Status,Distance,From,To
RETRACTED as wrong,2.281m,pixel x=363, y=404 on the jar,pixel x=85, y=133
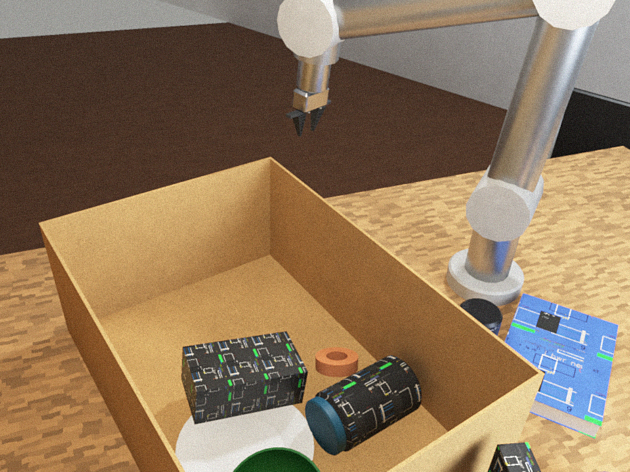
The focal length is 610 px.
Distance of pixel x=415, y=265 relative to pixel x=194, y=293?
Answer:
0.434m
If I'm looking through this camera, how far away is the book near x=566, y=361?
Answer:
0.973m
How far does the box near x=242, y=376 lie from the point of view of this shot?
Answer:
0.838m
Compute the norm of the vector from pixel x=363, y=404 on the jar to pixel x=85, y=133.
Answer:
2.948m
